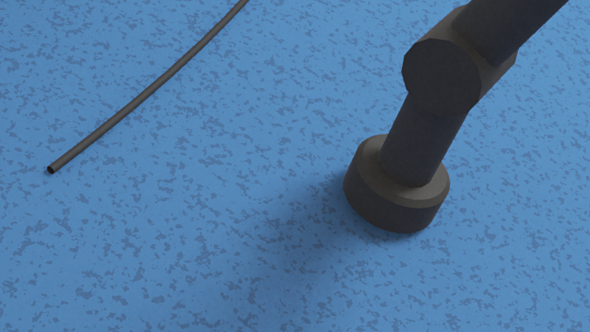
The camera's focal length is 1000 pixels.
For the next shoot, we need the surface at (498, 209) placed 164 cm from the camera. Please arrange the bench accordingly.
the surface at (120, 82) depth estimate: 72.8 cm
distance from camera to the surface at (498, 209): 75 cm
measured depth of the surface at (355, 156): 69.9 cm
